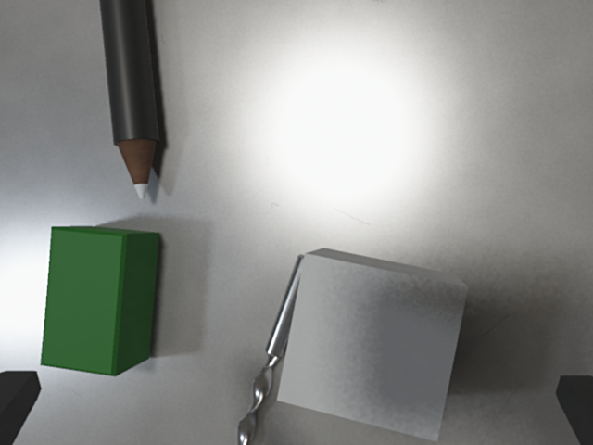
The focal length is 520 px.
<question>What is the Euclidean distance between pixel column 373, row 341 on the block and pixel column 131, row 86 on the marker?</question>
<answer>121 millimeters</answer>
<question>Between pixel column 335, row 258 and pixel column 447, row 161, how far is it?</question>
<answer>58 millimeters</answer>
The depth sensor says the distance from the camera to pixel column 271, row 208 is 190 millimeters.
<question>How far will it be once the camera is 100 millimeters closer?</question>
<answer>90 millimeters</answer>
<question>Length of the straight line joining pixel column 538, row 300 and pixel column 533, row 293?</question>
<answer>3 millimeters</answer>
